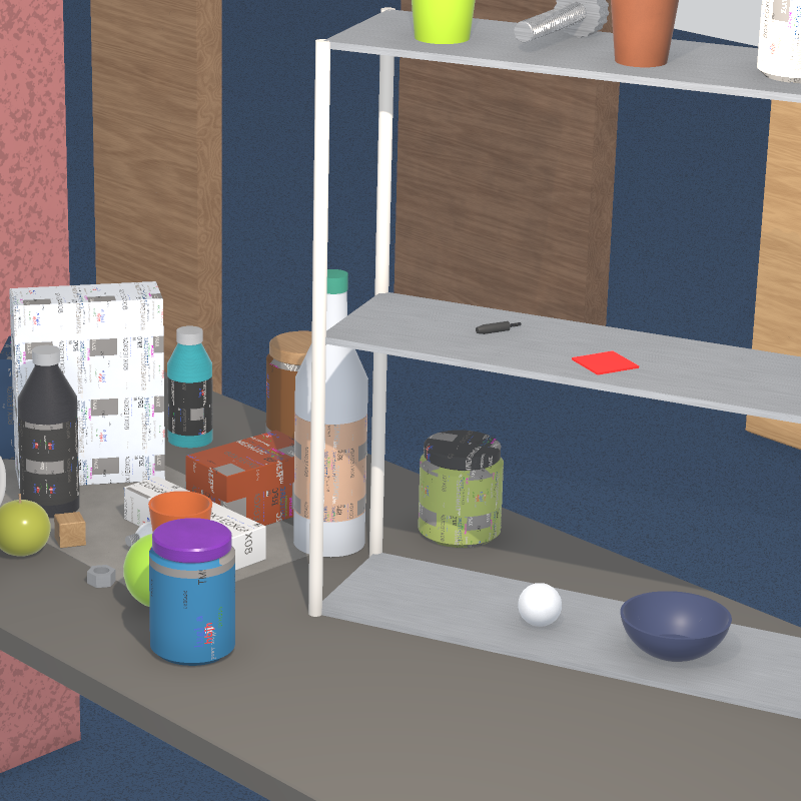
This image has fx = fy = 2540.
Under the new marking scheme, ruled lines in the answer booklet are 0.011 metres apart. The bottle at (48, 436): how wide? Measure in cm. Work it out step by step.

Depth ≈ 273.9 cm
Endpoints: (18, 432), (77, 430)
Apparent size = √((77 − 18)² + (432 − 430)²) = 59 px
Actual size = depth × apparent size / focal length = 273.9 × 59 / 2540 = 6.4 cm
